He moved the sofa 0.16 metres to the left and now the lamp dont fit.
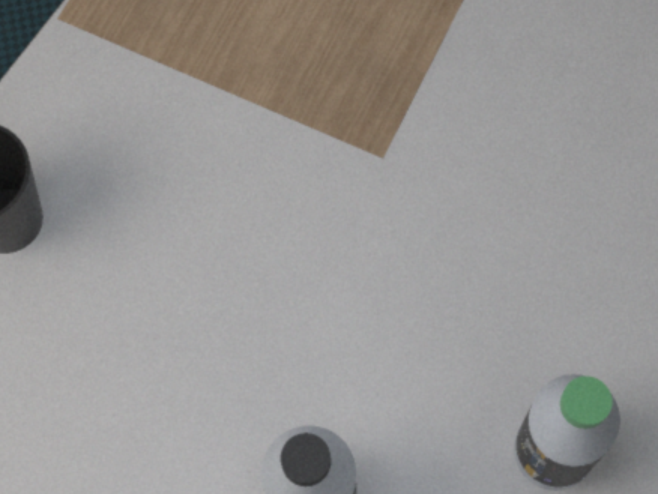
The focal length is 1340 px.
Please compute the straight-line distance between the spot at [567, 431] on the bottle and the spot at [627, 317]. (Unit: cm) 18.5
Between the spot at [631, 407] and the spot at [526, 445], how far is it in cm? 11.3
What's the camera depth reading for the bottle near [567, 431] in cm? 82.5
